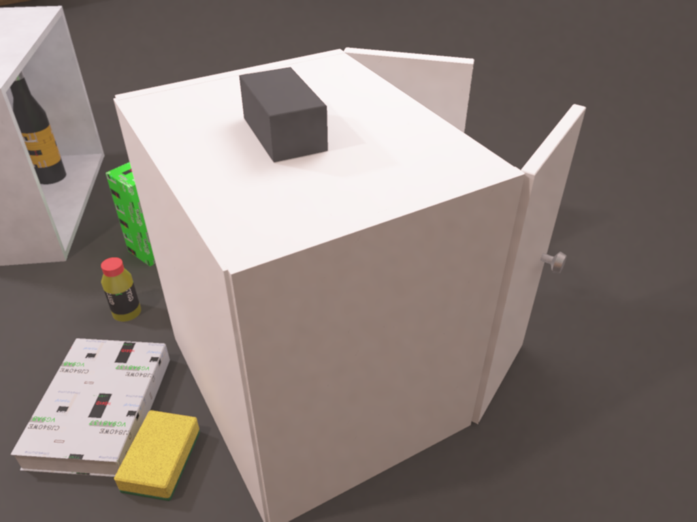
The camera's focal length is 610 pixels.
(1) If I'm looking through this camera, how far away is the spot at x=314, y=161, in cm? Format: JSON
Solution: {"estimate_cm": 58.8}
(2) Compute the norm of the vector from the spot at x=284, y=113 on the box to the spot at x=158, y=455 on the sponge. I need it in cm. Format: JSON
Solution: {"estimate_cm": 45.2}
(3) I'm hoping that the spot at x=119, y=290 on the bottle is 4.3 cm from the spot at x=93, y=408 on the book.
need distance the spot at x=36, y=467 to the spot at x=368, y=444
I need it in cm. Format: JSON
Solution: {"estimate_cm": 41.6}
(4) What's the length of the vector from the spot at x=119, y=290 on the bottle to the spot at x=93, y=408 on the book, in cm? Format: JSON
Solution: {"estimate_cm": 19.7}
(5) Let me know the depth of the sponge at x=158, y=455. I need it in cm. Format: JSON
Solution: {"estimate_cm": 75}
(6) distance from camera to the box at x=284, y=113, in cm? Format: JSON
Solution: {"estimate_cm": 55.9}
